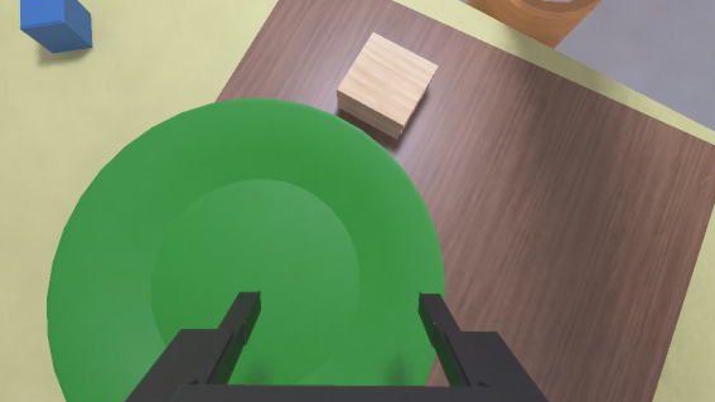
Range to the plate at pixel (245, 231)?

Approx. 23.9 cm

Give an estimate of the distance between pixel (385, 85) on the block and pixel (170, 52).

Approx. 16.6 cm

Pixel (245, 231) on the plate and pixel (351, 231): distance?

Approx. 7.2 cm

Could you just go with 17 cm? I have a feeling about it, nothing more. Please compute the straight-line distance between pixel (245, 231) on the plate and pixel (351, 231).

Approx. 7.2 cm

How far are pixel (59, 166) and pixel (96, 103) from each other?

Approx. 5.2 cm

